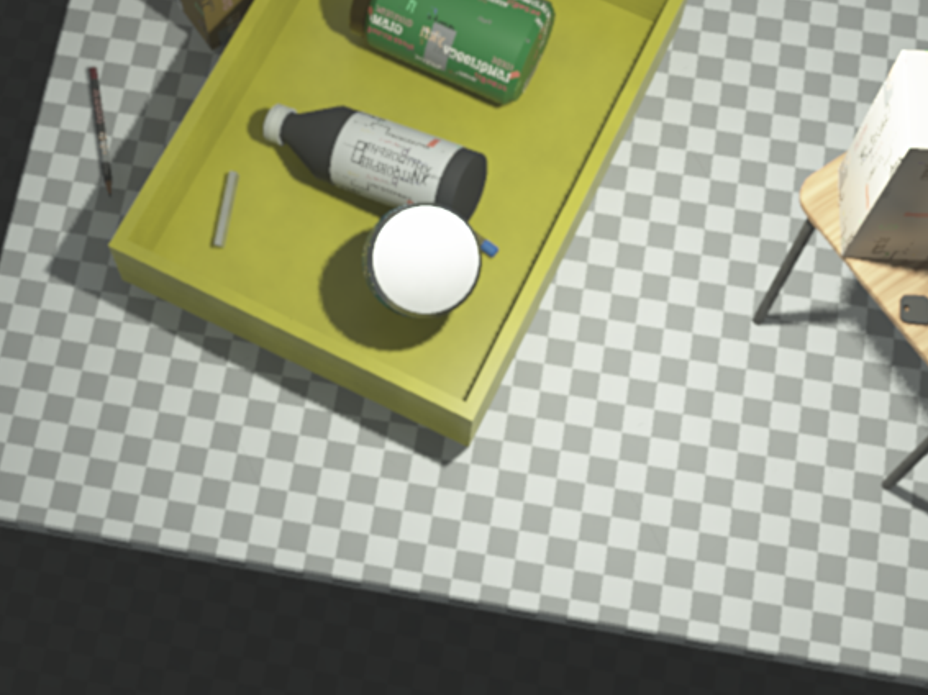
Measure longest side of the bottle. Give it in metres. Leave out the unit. 0.18
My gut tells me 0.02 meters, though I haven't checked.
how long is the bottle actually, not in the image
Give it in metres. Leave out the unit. 0.18
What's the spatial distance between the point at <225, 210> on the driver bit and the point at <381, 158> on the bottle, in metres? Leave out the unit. 0.14
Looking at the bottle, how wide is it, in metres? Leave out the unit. 0.06
